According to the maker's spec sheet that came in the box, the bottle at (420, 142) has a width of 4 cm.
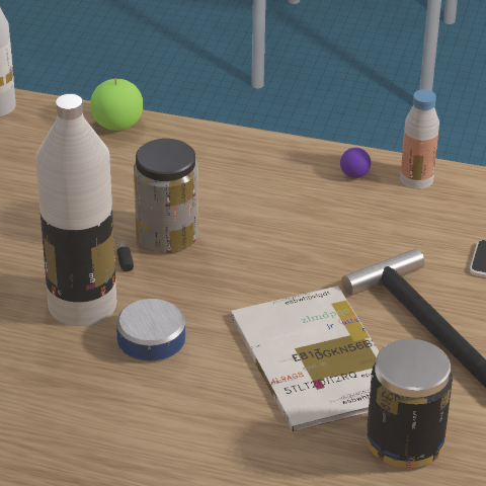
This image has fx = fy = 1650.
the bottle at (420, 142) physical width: 4 cm
